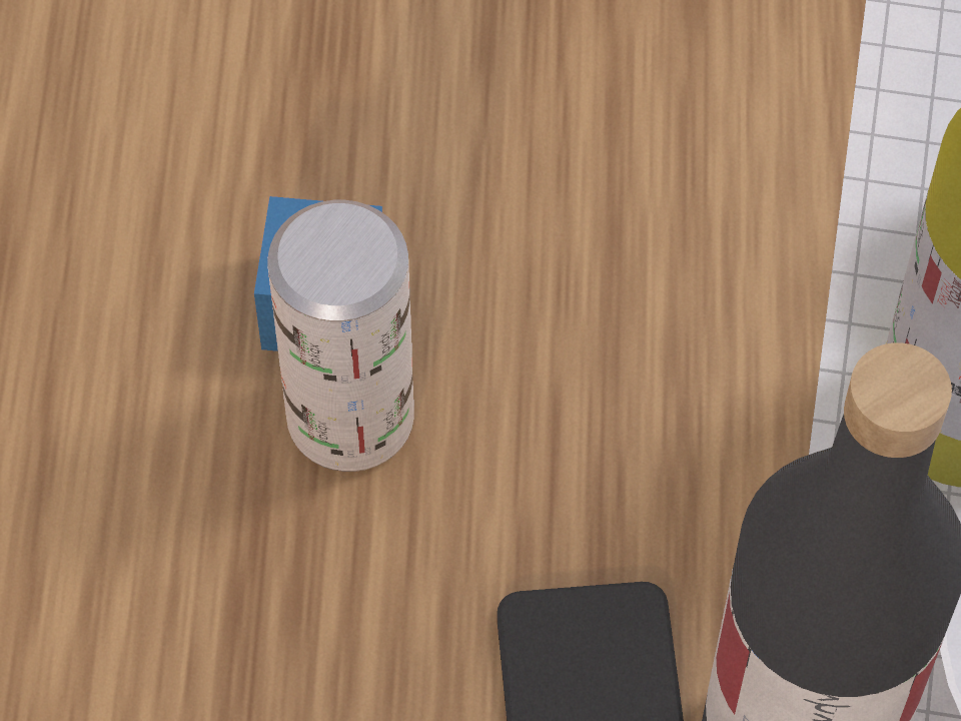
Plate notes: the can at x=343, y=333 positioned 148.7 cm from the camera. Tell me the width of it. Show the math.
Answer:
Depth = 148.7 cm (from the question)
Opposite edges: (277, 340), (411, 330)
Size in pixels = √((411 - 277)² + (340 - 330)²) = 134 px
Focal length ≈ 2760 px
Real size = depth · size in pixels / focal length = 148.7 · 134 / 2760 = 7.2 cm
